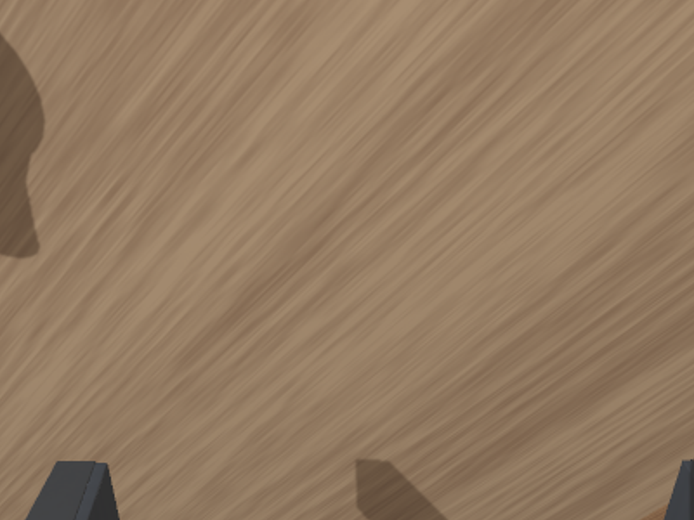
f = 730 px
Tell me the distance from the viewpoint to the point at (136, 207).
~16cm

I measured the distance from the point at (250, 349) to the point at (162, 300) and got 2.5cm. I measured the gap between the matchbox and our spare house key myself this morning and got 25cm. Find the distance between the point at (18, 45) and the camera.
~13.9cm

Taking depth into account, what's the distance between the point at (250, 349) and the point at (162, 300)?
2.5cm

